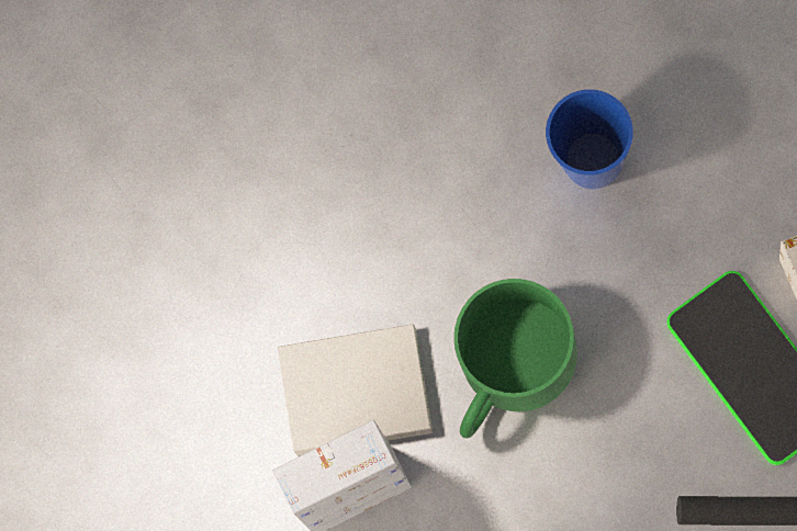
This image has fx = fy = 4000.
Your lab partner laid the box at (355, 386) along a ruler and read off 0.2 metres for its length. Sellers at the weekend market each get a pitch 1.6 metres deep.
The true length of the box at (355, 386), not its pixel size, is 0.2 metres.
